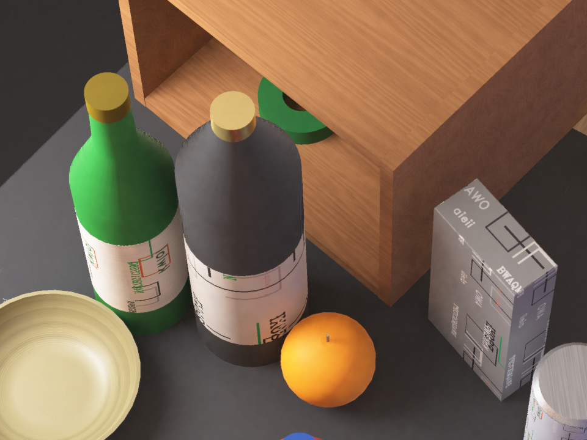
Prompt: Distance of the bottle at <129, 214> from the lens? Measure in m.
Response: The distance from the camera to the bottle at <129, 214> is 1.64 m.

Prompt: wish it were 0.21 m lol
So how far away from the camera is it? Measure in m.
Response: The distance between the lens and the bottle at <129, 214> is 1.64 m.

